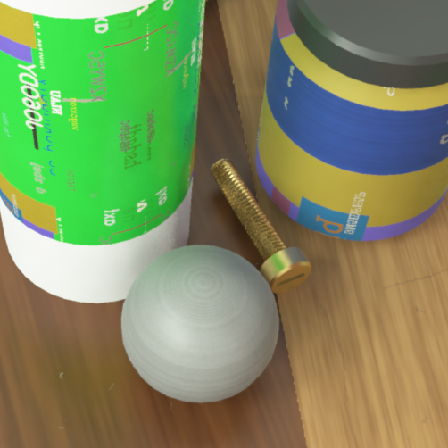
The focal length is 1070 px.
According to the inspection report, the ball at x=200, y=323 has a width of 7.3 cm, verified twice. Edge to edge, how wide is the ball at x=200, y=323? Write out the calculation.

Physical span = 7.3 cm (given)
No estimate is needed, so the answer is 7.3 cm.
